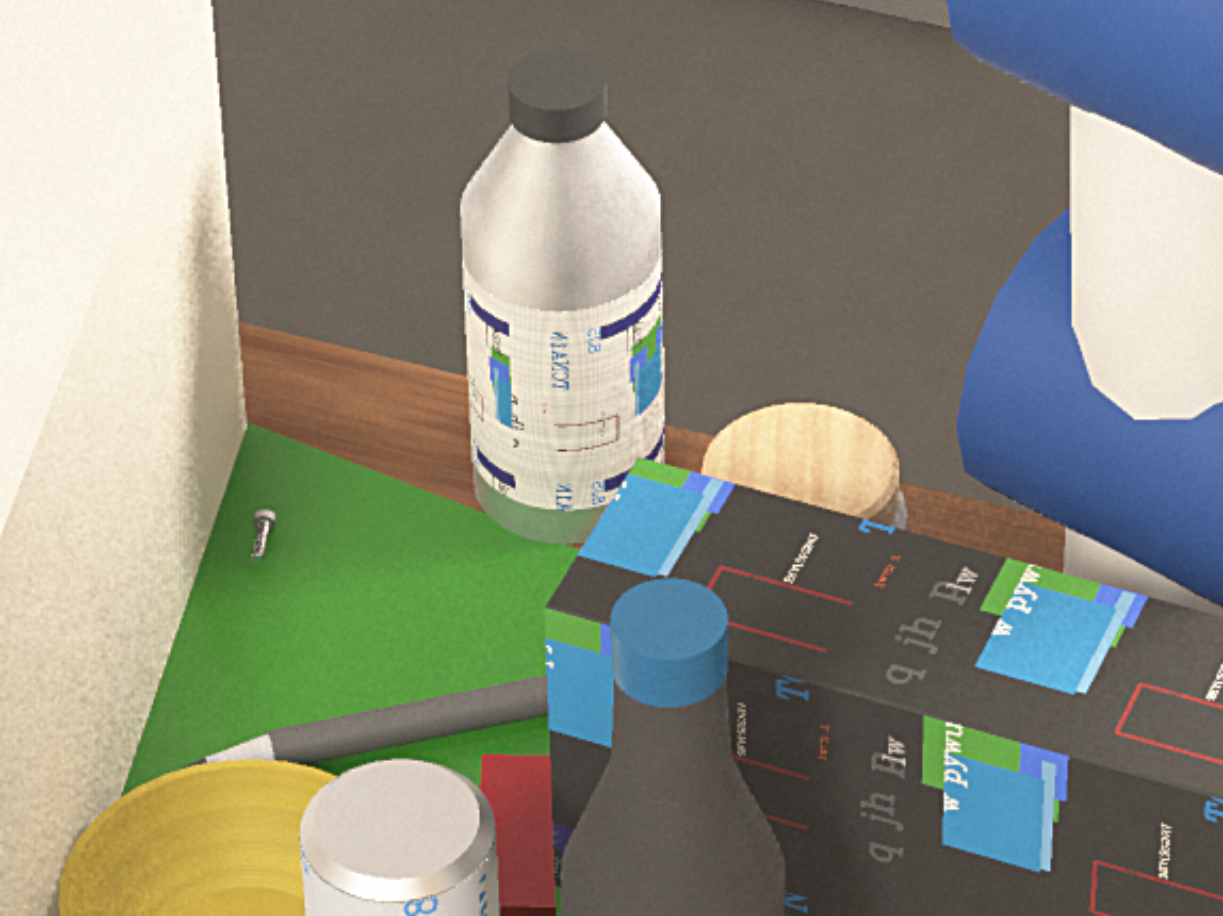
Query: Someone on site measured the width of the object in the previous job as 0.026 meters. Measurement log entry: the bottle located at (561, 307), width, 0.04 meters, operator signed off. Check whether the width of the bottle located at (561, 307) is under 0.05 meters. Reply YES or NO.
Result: YES
